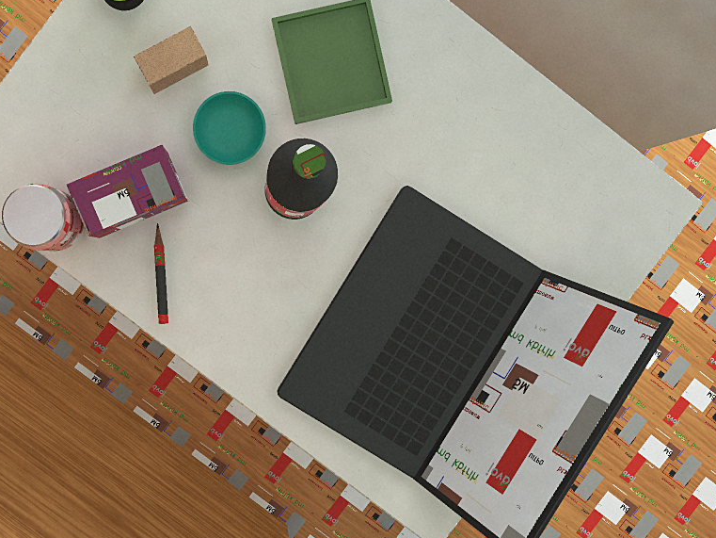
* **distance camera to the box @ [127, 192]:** 99.9cm
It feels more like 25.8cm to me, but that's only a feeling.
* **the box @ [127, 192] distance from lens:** 99.9cm
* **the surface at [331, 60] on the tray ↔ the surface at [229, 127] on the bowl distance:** 15.7cm
